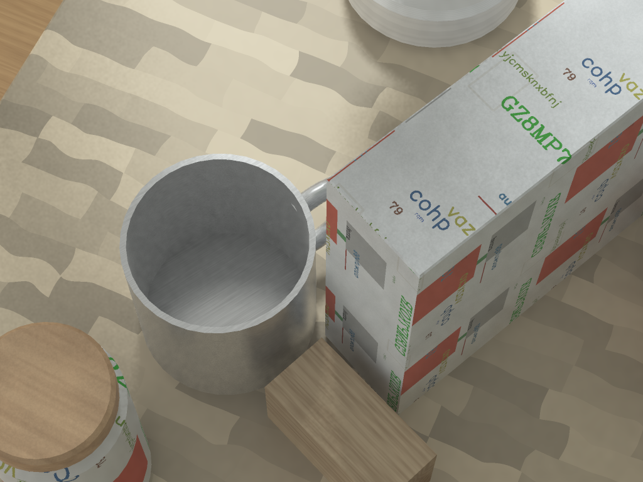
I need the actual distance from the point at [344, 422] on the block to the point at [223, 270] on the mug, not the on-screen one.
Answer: Roughly 12.1 centimeters.
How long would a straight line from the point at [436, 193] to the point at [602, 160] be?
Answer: Roughly 9 centimeters.
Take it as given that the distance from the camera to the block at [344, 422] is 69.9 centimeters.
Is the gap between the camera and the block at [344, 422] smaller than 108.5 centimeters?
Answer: Yes.
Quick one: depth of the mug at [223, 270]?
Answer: Roughly 77.7 centimeters.
